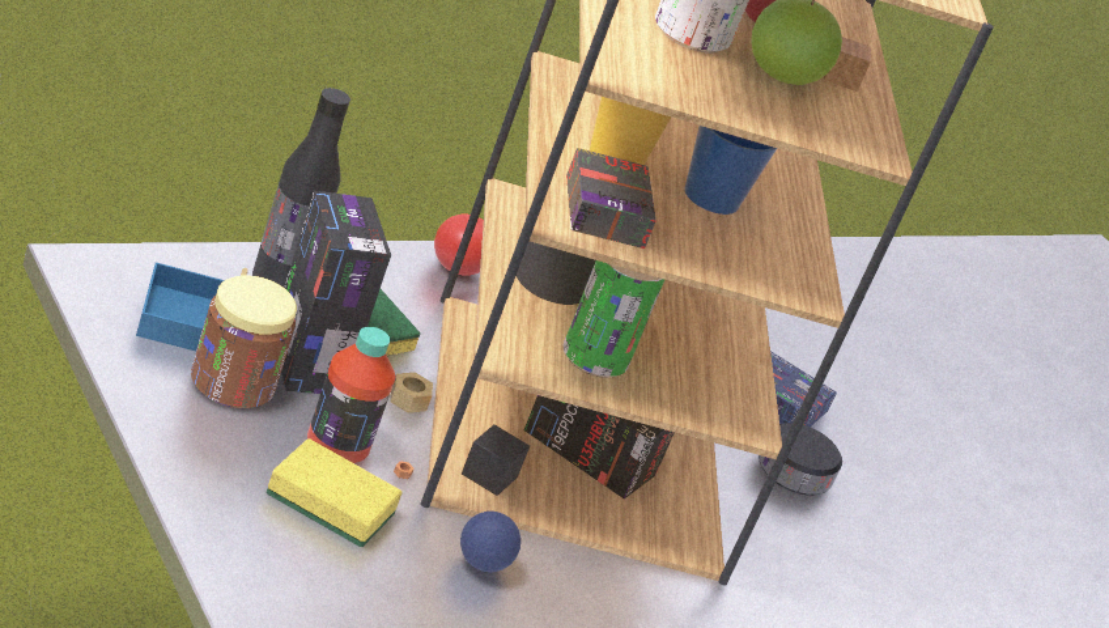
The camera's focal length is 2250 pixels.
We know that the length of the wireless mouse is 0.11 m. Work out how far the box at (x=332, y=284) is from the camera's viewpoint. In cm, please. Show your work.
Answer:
Physical size ~ 20.3 cm
Endpoints: (300, 392), (360, 196)
Apparent size = sqrt((360 - 300)**2 + (392 - 196)**2) = 205 px
Depth = focal length * physical size / apparent size = 2250 * 20.3 / 205 = 222.8 cm
